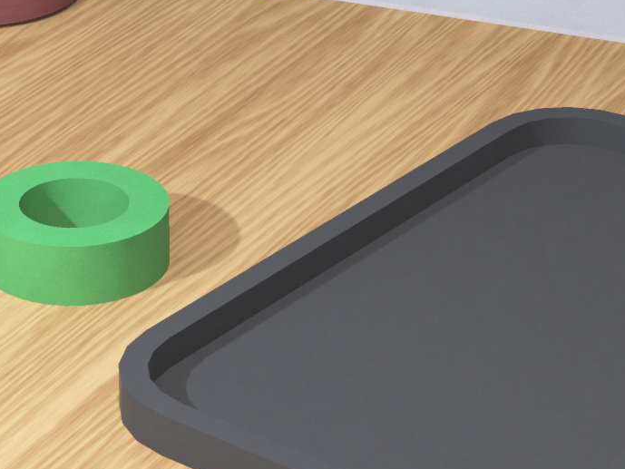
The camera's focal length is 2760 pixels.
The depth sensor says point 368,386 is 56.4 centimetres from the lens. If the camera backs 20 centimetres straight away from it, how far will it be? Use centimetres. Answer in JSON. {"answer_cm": 76.4}
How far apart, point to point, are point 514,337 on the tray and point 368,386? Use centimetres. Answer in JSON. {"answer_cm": 3.8}
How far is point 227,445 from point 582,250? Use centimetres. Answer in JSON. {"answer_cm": 12.2}
